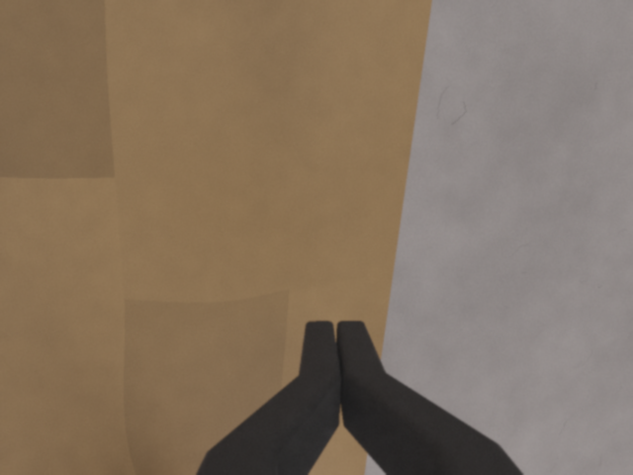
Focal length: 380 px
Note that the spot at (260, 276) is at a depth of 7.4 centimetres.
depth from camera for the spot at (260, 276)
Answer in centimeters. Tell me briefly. The range from the camera to the spot at (260, 276) is 7.4 centimetres.
